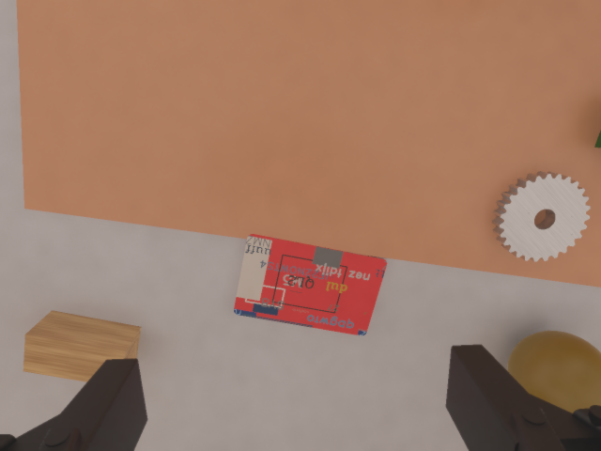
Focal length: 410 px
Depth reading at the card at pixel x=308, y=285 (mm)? 249
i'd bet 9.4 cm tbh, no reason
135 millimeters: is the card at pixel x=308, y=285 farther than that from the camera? yes
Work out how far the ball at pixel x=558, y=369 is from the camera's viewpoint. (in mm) 225
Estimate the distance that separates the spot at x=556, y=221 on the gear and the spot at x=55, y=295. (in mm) 300
